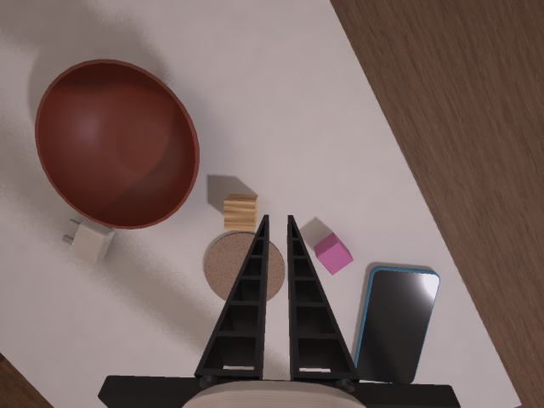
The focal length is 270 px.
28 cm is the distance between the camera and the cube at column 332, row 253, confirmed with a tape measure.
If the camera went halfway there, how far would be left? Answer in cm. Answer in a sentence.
That comes to 14 cm.
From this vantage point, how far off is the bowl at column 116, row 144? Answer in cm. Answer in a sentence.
The camera is separated from the bowl at column 116, row 144 by 29 cm.
